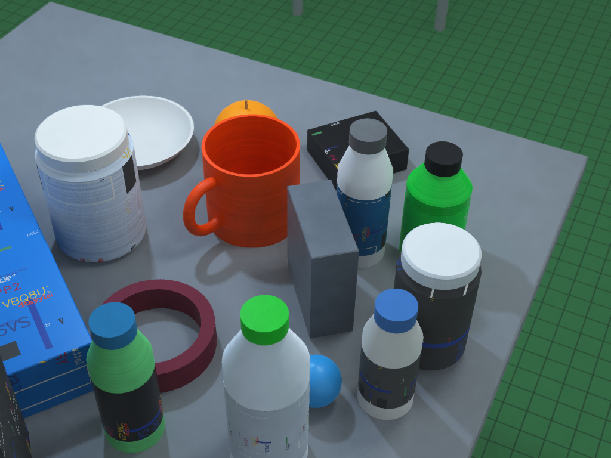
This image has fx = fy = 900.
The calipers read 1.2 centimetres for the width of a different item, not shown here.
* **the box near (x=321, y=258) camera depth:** 67.6 centimetres
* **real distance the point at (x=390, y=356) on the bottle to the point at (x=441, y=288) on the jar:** 6.2 centimetres
